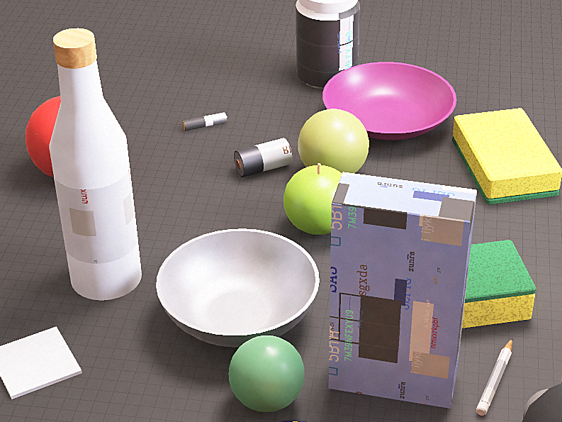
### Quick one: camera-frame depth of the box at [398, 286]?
32.8 inches

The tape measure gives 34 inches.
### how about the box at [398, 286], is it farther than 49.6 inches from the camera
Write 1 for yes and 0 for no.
0

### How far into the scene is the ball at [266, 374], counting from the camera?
35 inches

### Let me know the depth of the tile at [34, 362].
38.2 inches

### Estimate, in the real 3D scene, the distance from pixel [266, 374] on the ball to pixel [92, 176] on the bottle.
8.4 inches

